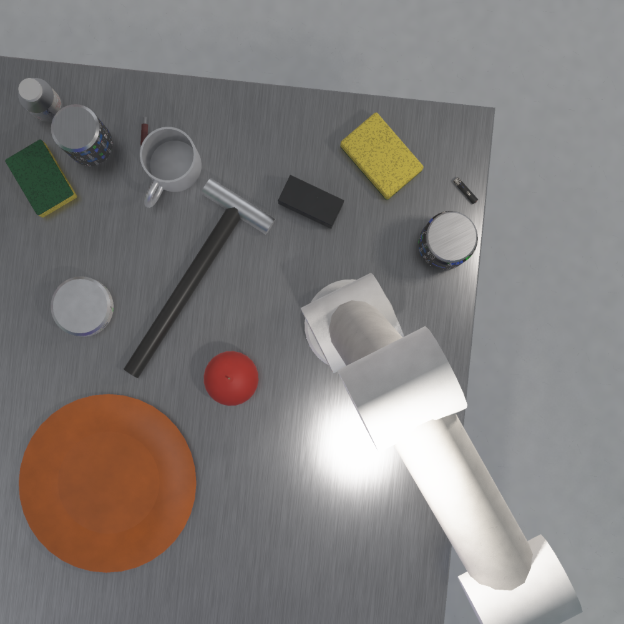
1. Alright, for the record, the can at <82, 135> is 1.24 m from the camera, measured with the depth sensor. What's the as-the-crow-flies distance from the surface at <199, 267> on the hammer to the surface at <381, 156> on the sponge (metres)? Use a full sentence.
As the crow flies, the surface at <199, 267> on the hammer to the surface at <381, 156> on the sponge is 0.22 m.
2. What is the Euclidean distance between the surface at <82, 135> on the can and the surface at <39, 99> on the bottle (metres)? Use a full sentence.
The 3D distance between the surface at <82, 135> on the can and the surface at <39, 99> on the bottle comes to 0.06 m.
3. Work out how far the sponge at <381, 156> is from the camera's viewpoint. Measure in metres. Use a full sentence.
Seen from the camera, the sponge at <381, 156> lies at a depth of 1.31 m.
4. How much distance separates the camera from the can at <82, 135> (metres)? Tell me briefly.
The depth of the can at <82, 135> is 1.24 m.
